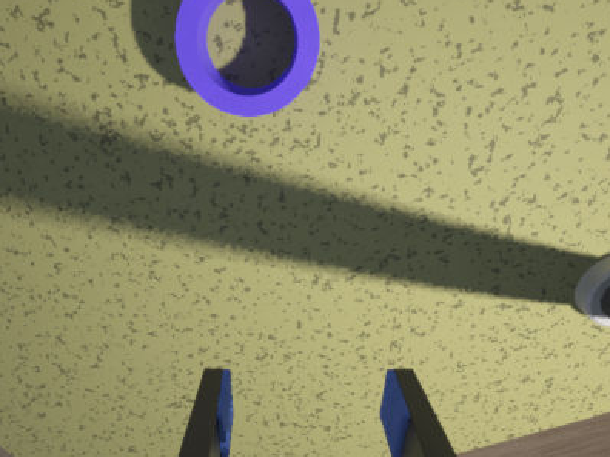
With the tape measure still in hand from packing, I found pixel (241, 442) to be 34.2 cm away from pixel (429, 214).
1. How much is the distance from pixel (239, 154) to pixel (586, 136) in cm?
26.7cm.
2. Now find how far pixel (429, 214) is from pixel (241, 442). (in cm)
34.2cm.
